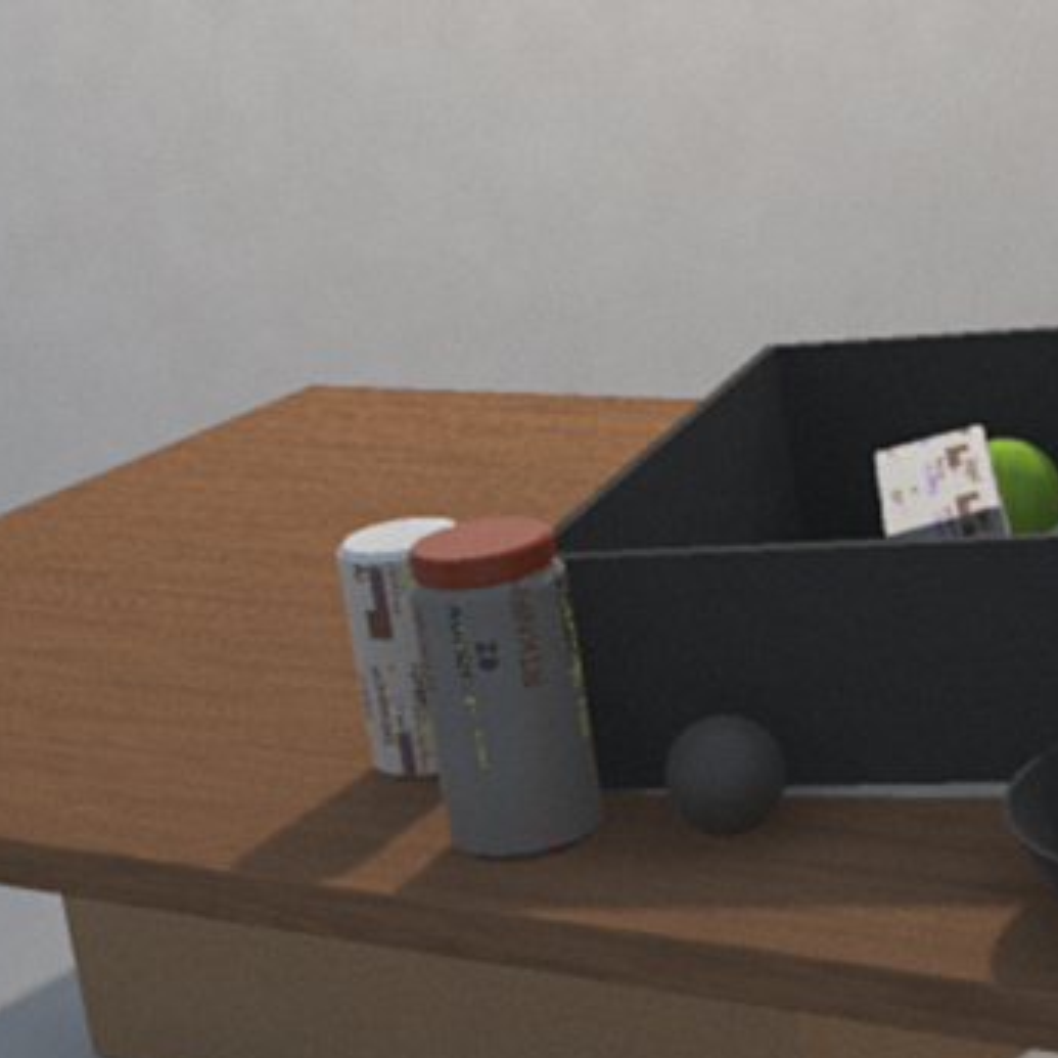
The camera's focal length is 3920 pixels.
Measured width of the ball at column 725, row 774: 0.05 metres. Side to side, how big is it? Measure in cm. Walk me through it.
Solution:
Actual size = 5.0 cm (given)
There's nothing to calculate: the width is 5.0 cm.
